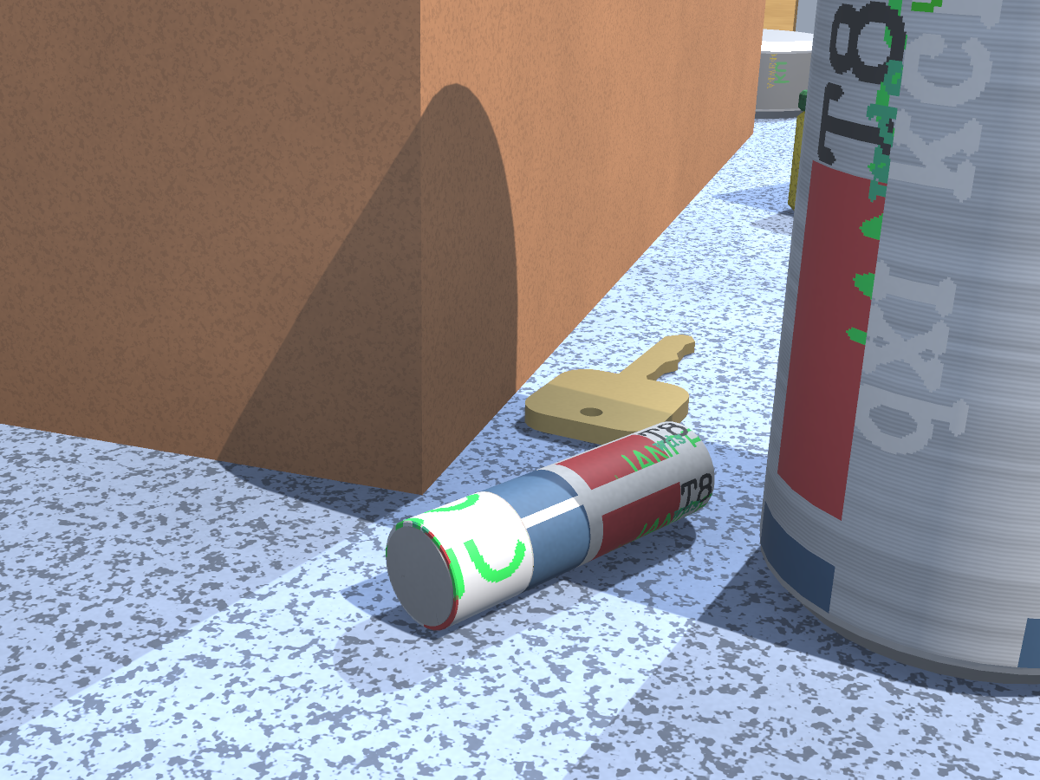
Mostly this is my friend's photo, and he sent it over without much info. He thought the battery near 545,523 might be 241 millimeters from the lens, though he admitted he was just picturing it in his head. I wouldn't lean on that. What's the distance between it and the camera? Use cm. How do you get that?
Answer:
Real size ≈ 1.4 cm
Opposite edges: (529, 472), (572, 569)
Size in the image = √((572 − 529)² + (569 − 472)²) = 106 px
Focal length ≈ 1210 px
Depth = focal length × real size / size in the image = 1210 × 1.4 / 106 = 16.0 cm
